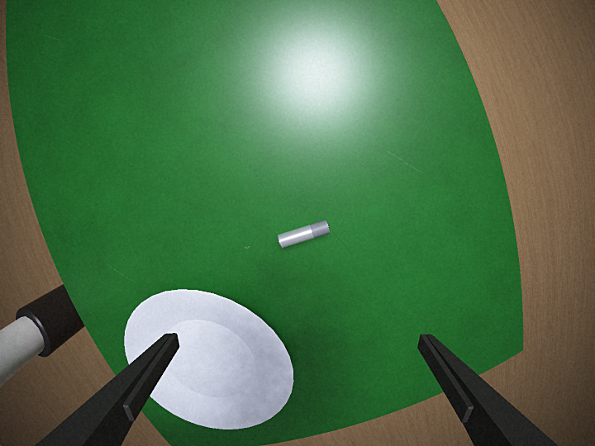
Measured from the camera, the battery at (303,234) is 29cm away.
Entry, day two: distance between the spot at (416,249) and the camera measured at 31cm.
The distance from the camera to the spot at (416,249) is 31cm.
